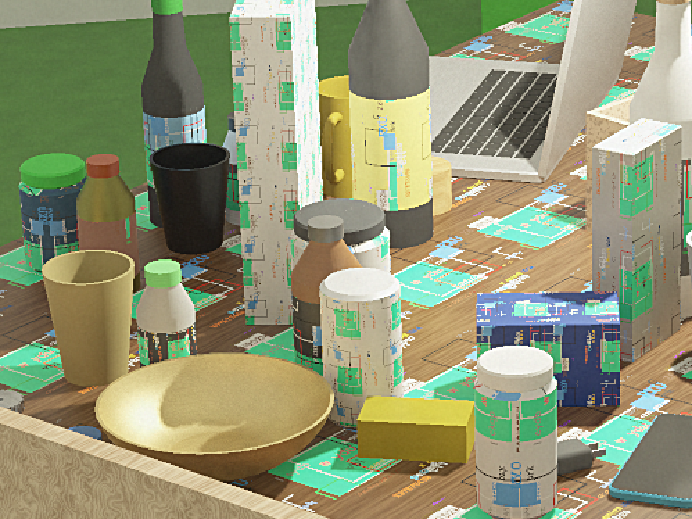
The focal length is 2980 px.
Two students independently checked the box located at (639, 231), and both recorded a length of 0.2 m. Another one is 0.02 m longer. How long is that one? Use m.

0.22 m

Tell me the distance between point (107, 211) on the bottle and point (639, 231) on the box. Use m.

0.49 m

